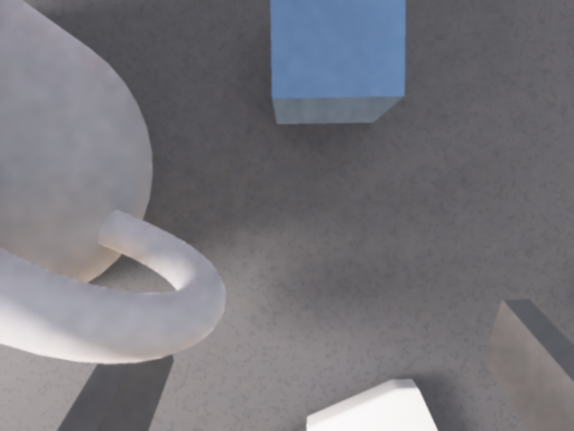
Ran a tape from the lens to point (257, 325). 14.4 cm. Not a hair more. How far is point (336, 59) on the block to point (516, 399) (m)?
0.113 meters.

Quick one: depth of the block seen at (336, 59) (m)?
0.099 meters.

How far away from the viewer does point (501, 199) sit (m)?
0.139 meters.

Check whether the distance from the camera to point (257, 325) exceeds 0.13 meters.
Yep.

